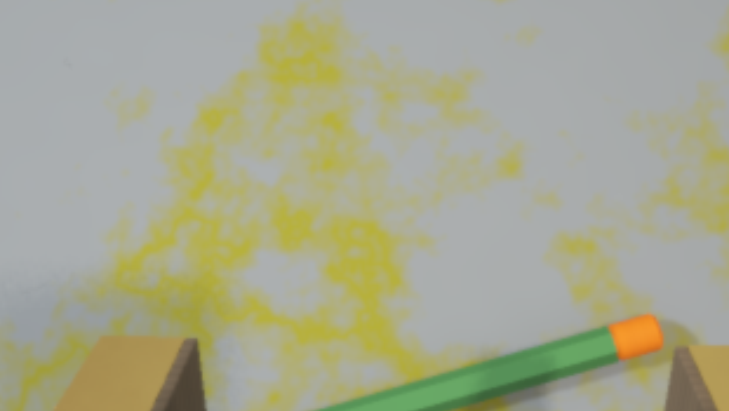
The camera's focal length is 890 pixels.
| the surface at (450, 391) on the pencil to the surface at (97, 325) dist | 104 mm |
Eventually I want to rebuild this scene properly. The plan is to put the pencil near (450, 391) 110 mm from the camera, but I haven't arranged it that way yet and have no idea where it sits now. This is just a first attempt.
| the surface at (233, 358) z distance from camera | 251 mm |
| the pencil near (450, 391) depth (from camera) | 231 mm |
